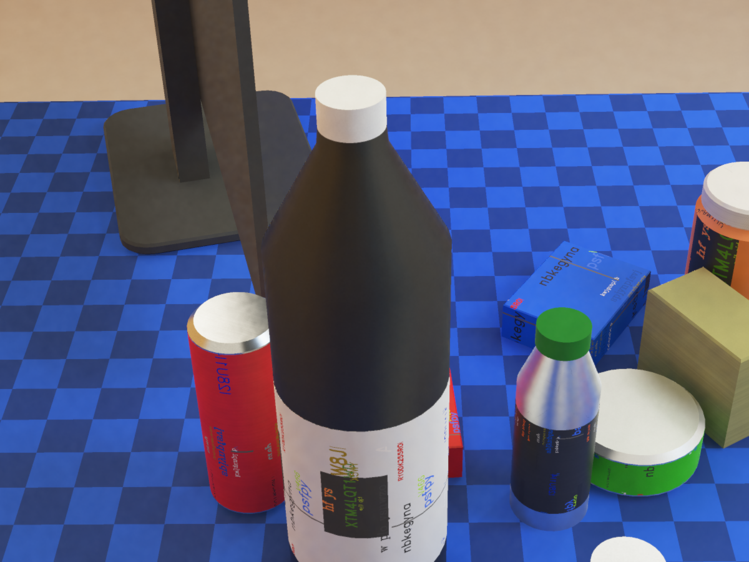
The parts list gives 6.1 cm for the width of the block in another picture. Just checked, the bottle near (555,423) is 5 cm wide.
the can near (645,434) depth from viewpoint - 82 cm
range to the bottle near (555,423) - 75 cm
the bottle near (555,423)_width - 5 cm
